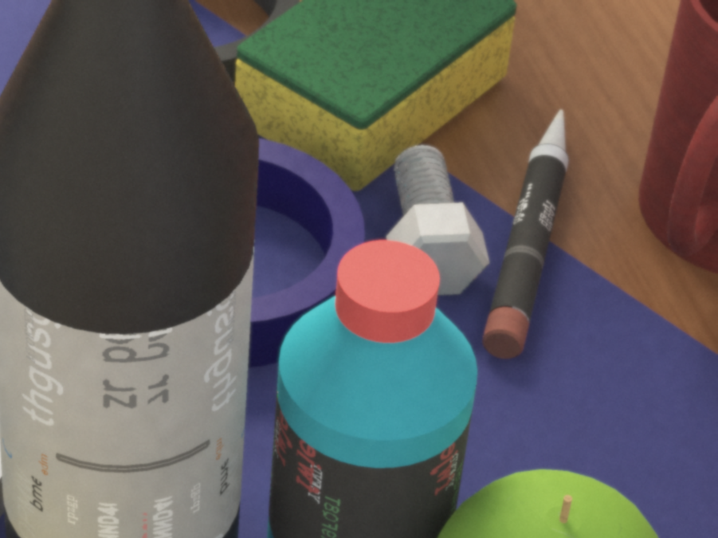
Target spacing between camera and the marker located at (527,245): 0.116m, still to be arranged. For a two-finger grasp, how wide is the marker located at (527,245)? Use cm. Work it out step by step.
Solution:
Distance ~ 85.1 cm
Opposite edges: (511, 229), (549, 238)
Size in pixels = sqrt((549 - 511)**2 + (238 - 229)**2) = 39 px
Focal length ~ 2280 px
Actual size = distance * size in pixels / focal length = 85.1 * 39 / 2280 = 1.5 cm
